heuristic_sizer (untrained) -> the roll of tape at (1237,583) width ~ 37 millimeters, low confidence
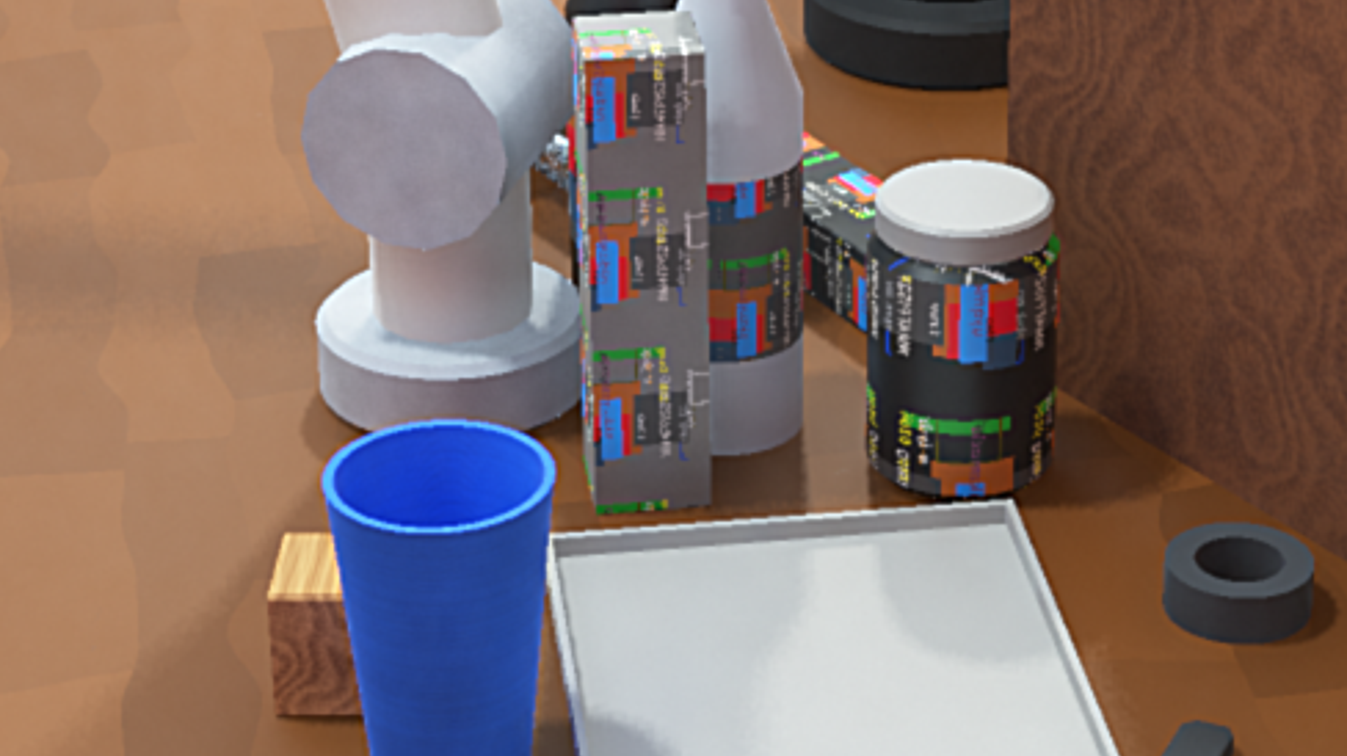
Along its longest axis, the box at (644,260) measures 189 millimeters.
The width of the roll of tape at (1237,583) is 52 millimeters.
